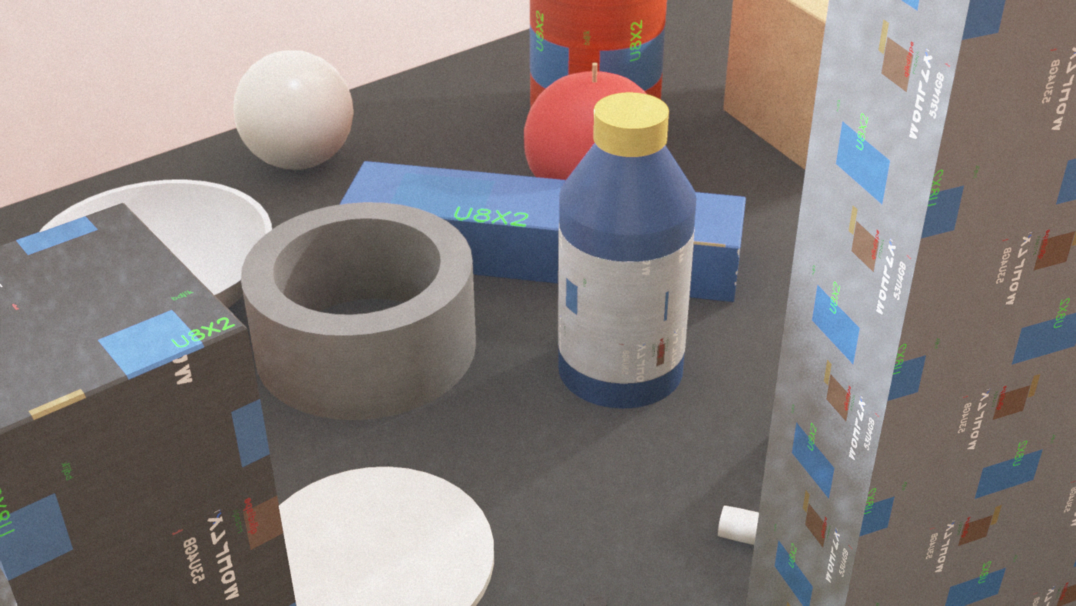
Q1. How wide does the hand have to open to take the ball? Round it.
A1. about 0.06 meters

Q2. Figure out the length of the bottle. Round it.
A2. about 0.14 meters

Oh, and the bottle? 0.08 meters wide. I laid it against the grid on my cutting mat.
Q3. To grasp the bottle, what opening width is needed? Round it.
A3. 0.08 meters

